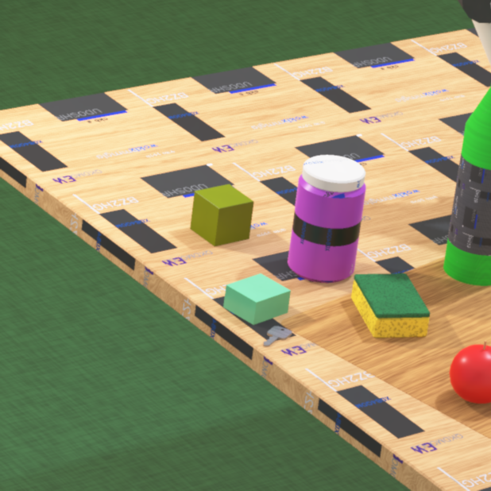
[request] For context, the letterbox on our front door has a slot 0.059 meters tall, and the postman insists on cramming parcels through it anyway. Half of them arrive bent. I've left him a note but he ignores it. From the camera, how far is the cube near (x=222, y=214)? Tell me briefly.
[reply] Along the camera's viewing axis, the cube near (x=222, y=214) is 3.73 meters out.
